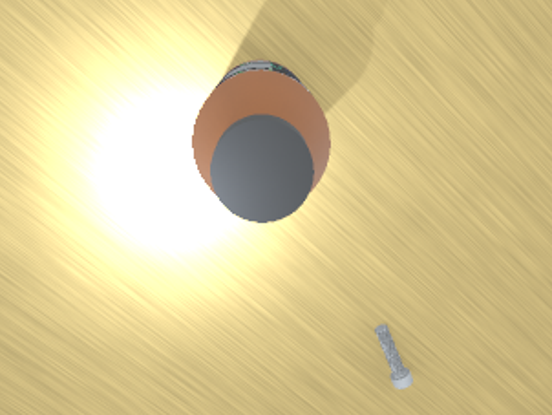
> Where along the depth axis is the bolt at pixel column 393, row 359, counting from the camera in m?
0.368 meters
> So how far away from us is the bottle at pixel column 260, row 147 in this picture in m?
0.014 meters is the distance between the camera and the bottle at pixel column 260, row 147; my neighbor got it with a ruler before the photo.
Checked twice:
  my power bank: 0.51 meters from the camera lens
About 0.185 meters, going by the photo. Is 0.014 meters a typo?
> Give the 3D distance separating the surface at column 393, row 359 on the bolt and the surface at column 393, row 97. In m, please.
0.149 meters
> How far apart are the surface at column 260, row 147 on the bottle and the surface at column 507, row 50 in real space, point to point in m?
0.204 meters
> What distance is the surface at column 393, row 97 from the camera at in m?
0.34 meters
